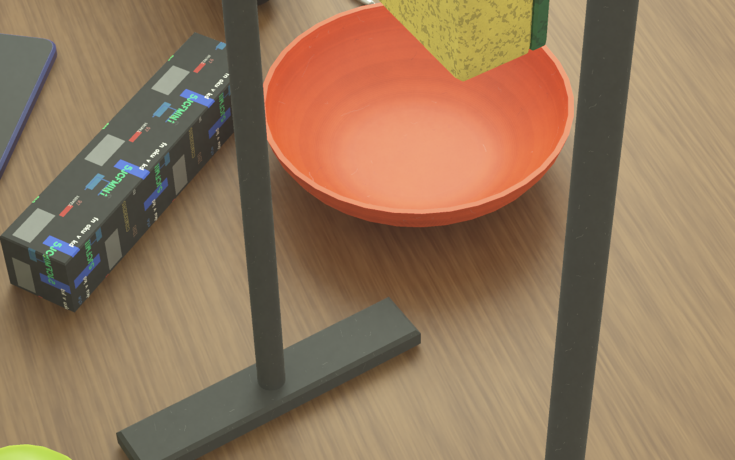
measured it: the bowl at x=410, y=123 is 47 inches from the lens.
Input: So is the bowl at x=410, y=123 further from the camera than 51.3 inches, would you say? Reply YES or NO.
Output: NO
